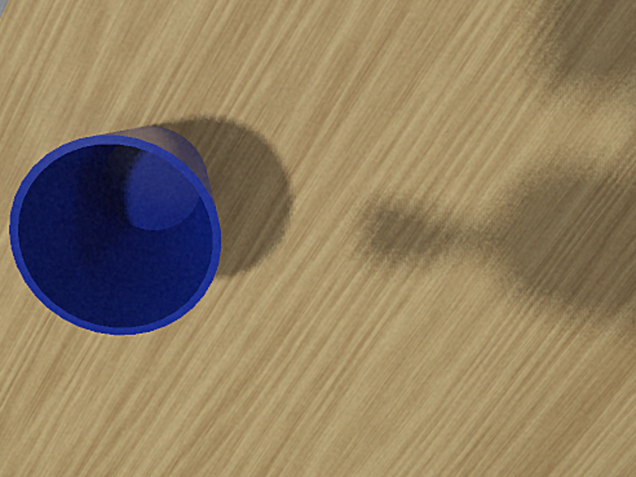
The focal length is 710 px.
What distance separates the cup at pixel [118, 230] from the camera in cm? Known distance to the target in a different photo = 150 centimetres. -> The cup at pixel [118, 230] has a depth from the camera of 31.7 centimetres.
